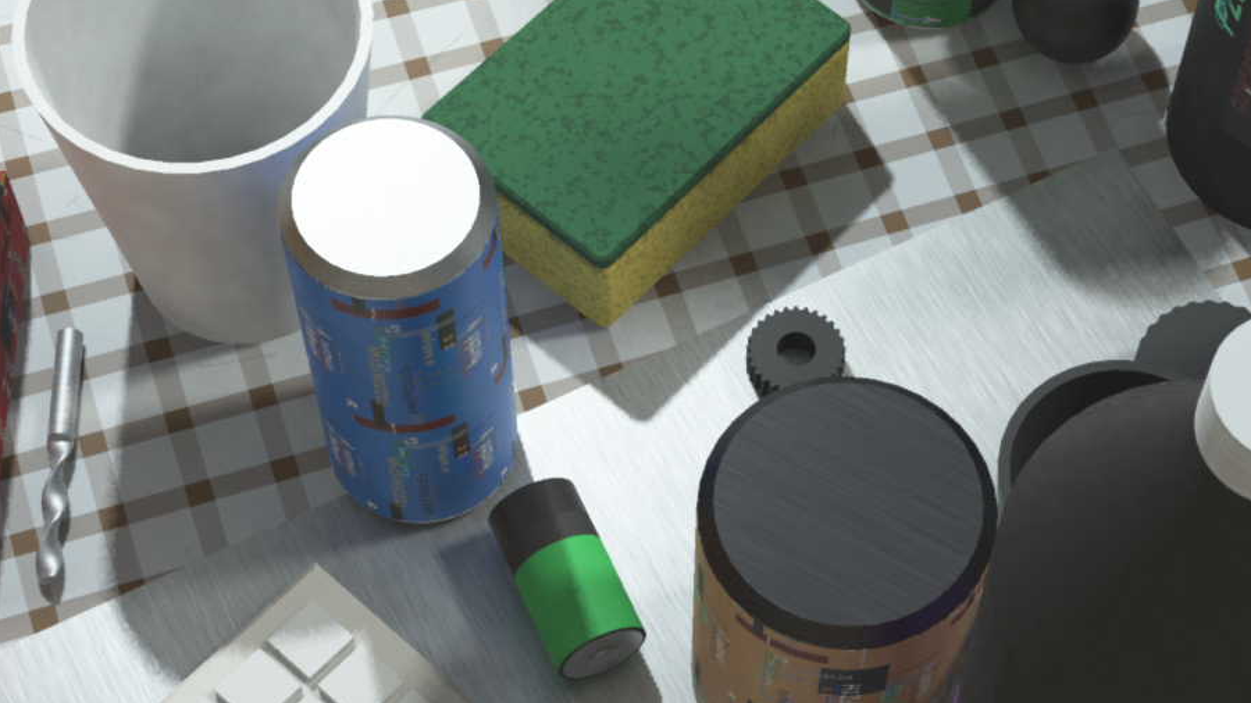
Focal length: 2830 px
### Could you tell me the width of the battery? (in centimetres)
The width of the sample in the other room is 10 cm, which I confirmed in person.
2.5 cm

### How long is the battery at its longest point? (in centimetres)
5.5 cm

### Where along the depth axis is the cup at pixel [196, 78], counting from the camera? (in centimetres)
81.1 cm

